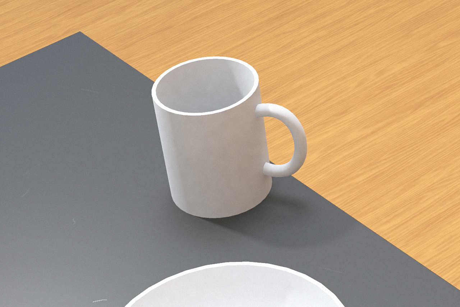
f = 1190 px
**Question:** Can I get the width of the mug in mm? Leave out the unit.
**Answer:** 109

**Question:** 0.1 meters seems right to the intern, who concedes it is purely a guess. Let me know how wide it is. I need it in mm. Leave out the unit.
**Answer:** 109

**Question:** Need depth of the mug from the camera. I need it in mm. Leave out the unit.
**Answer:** 894

